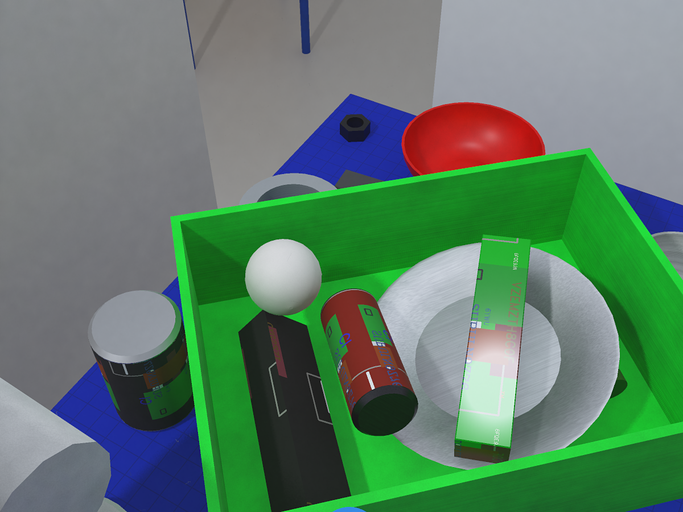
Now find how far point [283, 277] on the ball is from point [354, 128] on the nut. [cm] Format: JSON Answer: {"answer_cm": 34.1}
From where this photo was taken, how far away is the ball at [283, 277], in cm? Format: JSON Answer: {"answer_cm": 66.1}
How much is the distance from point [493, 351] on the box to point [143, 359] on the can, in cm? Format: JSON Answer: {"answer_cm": 27.6}
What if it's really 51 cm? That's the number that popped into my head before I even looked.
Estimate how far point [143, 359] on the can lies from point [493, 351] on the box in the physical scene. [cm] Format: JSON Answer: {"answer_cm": 27.6}
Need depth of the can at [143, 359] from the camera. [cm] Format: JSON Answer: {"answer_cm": 61.4}
